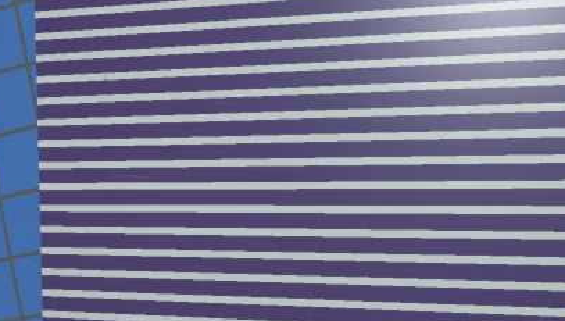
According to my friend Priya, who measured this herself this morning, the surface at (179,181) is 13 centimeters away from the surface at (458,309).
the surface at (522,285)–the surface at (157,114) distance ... 16.9 centimeters
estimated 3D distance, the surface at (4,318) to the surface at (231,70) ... 16.1 centimeters
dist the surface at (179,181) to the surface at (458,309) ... 13 centimeters
